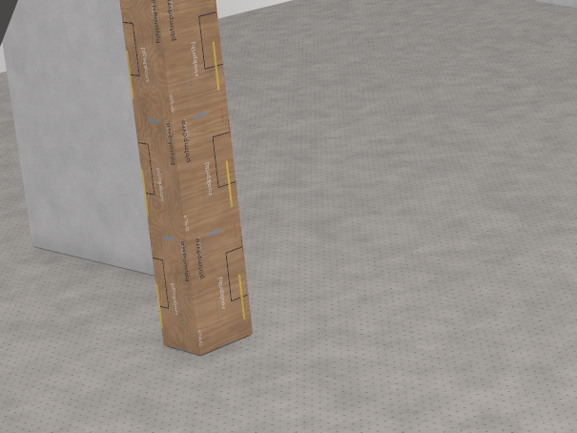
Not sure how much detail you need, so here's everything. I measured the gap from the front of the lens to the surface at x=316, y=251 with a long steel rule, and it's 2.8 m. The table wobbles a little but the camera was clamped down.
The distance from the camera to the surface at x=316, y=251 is 2.8 m.
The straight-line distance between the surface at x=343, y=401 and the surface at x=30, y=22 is 0.94 m.
